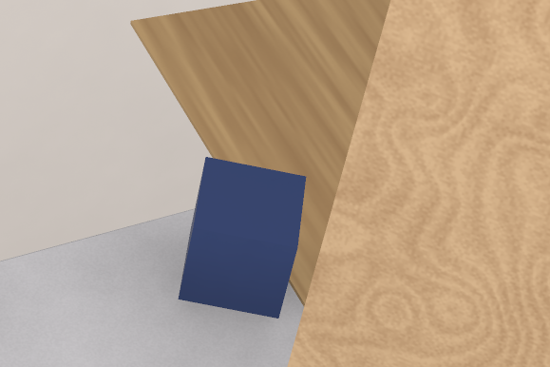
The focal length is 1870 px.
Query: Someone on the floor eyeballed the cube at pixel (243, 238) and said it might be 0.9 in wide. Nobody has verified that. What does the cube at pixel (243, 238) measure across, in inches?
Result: 1.2
